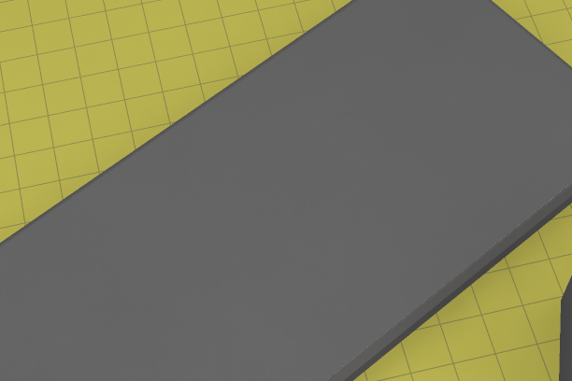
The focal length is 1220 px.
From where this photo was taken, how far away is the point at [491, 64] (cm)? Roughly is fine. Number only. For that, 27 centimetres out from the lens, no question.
27
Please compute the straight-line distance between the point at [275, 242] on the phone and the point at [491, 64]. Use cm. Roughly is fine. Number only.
6
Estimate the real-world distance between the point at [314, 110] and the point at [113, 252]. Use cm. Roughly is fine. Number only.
5
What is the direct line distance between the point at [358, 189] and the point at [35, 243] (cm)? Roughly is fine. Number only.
7
